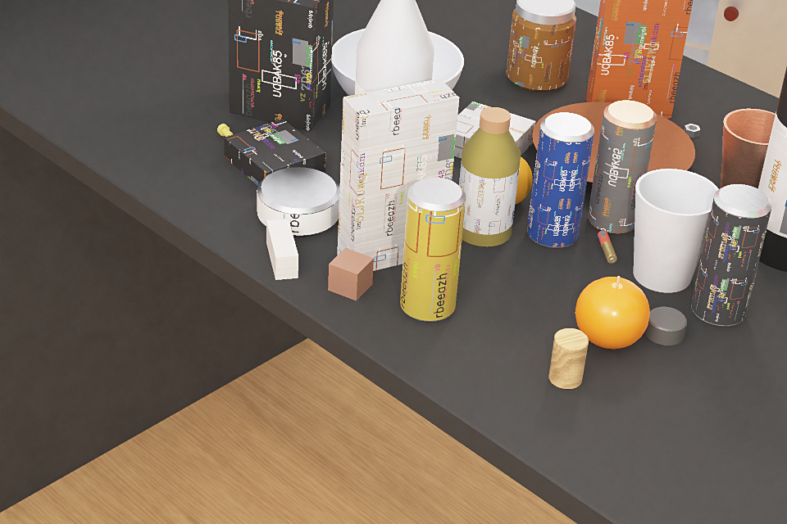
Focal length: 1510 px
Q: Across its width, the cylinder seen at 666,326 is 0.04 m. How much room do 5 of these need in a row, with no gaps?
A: 0.2 m.
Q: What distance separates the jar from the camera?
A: 2.07 m.
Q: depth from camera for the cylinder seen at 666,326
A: 1.66 m.
